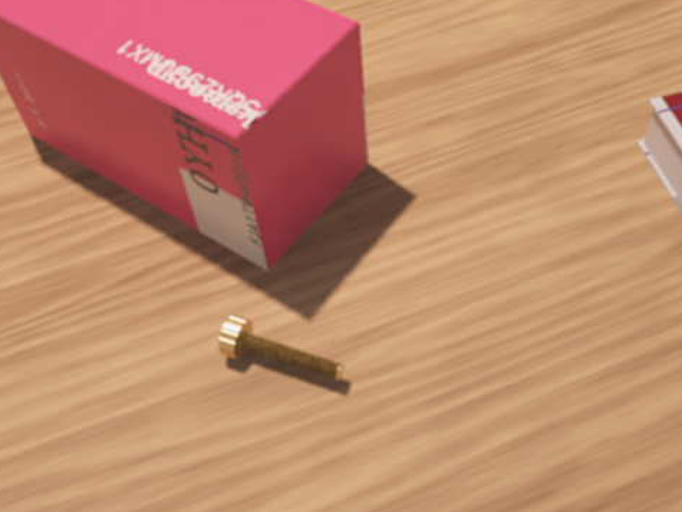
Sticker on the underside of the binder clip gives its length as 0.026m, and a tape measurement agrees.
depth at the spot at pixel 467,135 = 0.371m
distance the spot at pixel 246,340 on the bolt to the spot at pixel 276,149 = 0.066m
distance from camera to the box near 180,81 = 0.296m
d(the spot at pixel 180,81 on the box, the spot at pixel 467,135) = 0.129m
